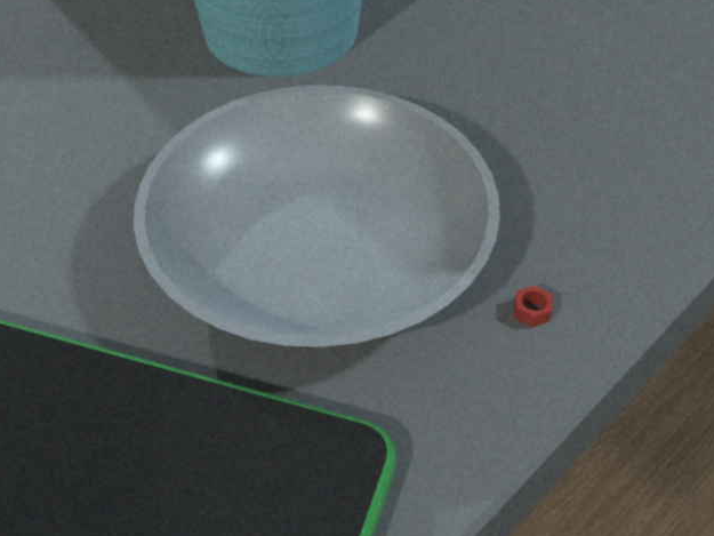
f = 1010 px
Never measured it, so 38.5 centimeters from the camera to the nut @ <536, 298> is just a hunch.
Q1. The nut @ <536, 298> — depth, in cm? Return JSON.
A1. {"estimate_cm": 27.6}

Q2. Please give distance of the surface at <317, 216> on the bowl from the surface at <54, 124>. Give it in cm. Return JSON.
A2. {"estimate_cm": 9.8}

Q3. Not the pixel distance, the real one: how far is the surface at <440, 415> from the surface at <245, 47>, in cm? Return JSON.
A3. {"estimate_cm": 14.9}

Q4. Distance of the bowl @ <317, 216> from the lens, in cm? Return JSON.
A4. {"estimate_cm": 29.4}

